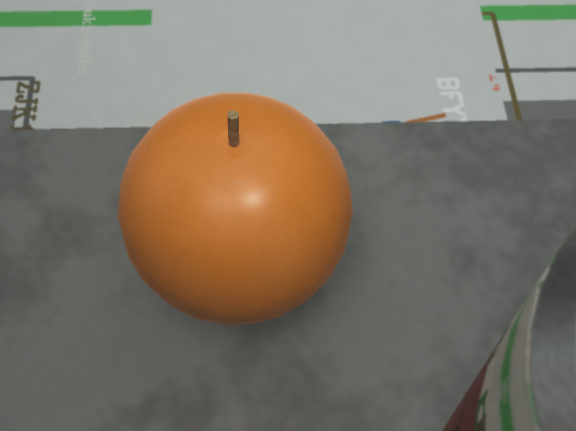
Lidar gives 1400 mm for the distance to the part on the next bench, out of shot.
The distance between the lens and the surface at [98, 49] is 277 mm.
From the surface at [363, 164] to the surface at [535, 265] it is 60 mm.
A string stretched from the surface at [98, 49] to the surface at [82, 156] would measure 45 mm.
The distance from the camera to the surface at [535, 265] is 238 mm.
